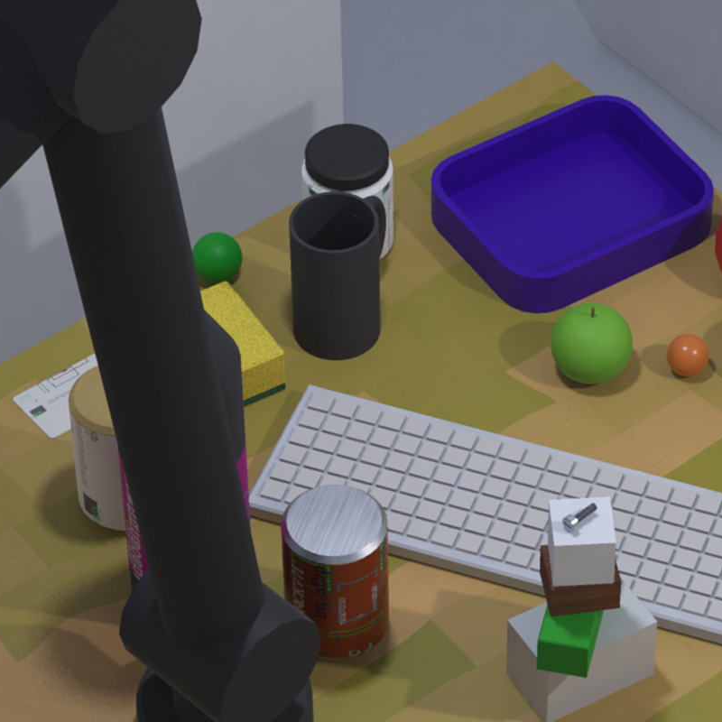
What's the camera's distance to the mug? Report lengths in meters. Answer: 2.65 metres
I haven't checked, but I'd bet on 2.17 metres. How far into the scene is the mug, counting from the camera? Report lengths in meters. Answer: 2.65 metres
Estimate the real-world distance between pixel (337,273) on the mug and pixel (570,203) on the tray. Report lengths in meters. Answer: 0.27 metres
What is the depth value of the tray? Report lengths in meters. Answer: 2.84 metres
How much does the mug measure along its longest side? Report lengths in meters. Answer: 0.13 metres
